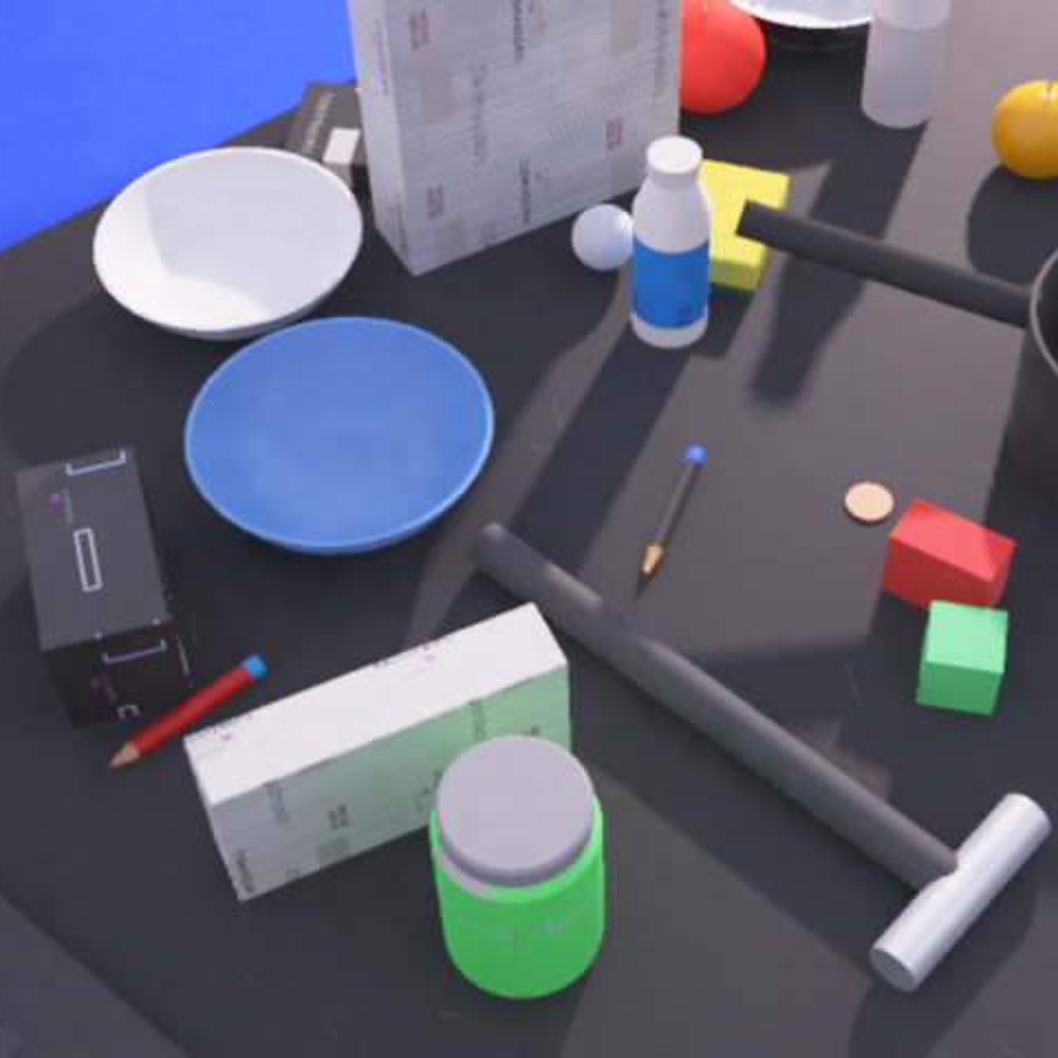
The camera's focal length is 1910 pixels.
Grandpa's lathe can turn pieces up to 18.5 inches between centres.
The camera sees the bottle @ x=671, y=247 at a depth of 43.1 inches.
